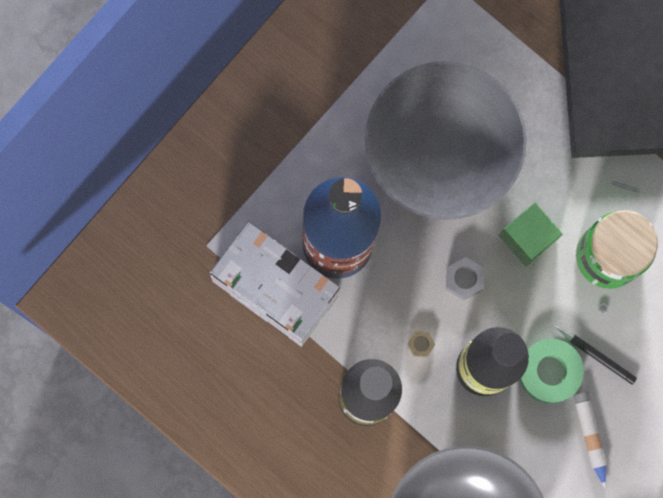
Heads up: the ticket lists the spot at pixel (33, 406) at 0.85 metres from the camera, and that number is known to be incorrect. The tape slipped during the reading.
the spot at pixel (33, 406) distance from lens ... 2.63 metres.
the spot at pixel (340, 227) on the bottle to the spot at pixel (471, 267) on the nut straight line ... 0.25 metres.
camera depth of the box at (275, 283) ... 1.8 metres.
